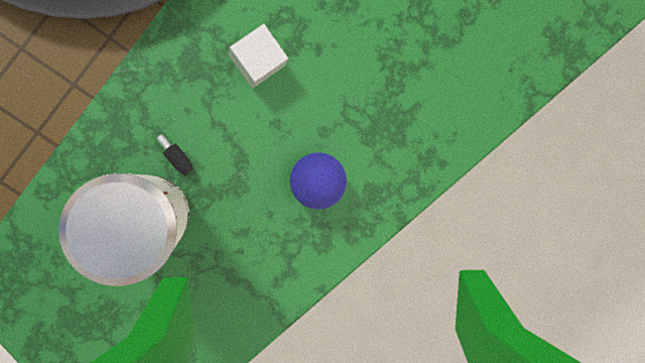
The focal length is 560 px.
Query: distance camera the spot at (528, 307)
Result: 110.4 centimeters
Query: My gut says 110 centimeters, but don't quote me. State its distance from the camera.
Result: 110.4 centimeters
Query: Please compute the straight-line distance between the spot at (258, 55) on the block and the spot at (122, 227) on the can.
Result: 16.5 centimeters
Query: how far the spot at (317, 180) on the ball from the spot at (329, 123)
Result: 6 centimeters
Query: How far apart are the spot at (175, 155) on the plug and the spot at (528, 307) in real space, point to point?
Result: 91.6 centimeters
